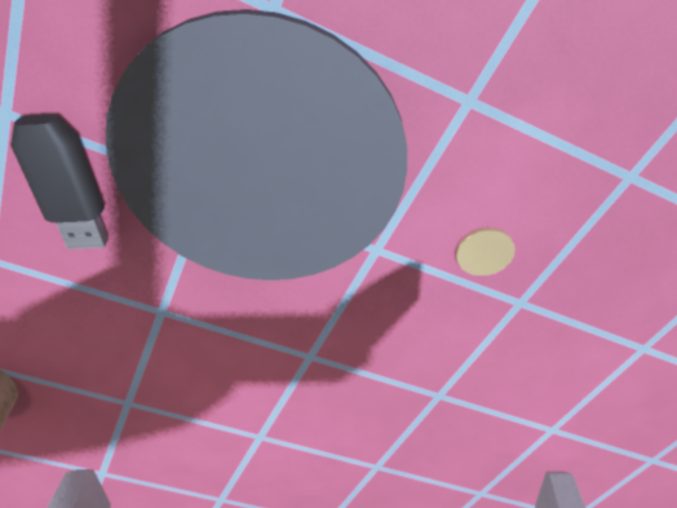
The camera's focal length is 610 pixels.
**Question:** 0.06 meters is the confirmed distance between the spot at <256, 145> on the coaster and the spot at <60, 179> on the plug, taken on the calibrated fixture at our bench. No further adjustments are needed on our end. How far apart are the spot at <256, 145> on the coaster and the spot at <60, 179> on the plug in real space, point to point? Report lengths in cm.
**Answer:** 6 centimetres.

